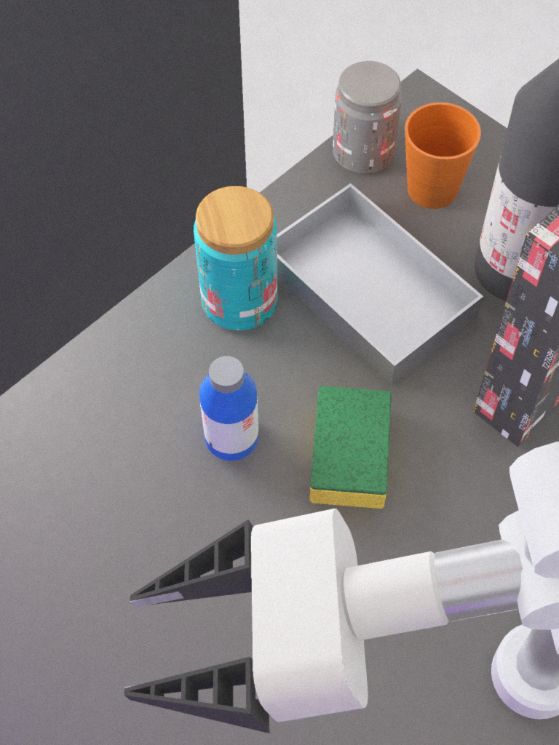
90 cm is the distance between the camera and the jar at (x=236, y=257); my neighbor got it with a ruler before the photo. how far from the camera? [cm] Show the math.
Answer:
Depth = 90.0 cm, as given
There's nothing to calculate: the depth is 90.0 cm.
